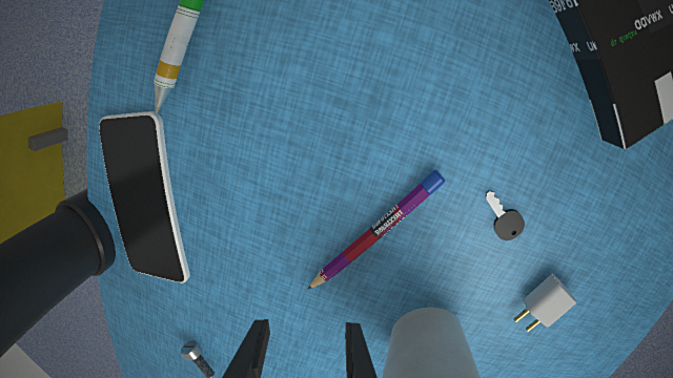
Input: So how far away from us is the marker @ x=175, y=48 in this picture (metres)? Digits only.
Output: 0.184
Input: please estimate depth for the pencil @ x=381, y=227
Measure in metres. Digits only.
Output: 0.208
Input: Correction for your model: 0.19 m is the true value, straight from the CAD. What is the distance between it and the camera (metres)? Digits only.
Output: 0.19
